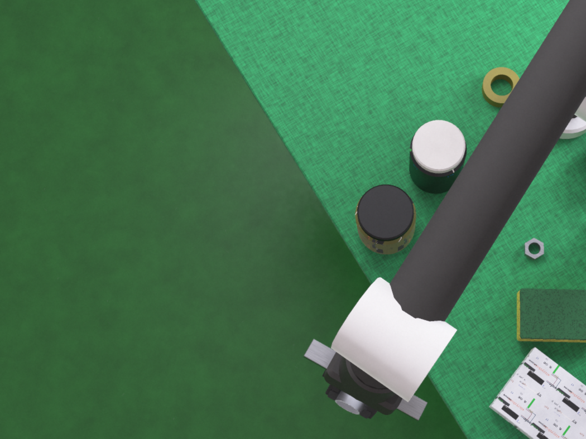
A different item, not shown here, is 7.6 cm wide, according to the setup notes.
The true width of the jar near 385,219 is 7.7 cm.
